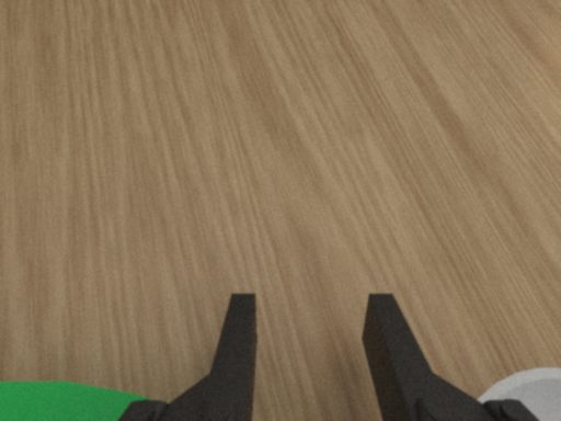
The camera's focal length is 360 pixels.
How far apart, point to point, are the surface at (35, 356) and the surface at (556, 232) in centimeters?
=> About 21.2 centimetres.
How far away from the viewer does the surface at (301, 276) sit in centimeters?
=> About 13.2 centimetres.
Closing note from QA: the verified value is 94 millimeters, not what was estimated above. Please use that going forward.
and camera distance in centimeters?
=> 9.4 centimetres.
